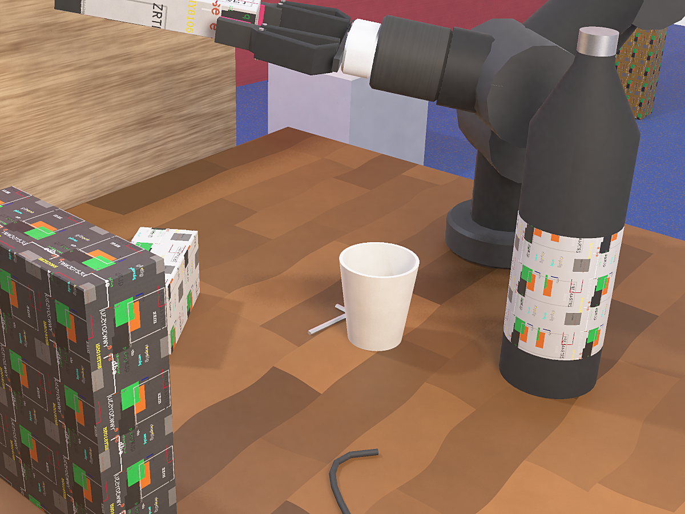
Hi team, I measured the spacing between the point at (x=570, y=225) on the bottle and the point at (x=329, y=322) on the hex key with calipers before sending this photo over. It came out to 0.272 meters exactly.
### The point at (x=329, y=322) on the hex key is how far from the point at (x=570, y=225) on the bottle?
0.272 meters

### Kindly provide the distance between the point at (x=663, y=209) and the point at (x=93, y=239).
2.443 meters

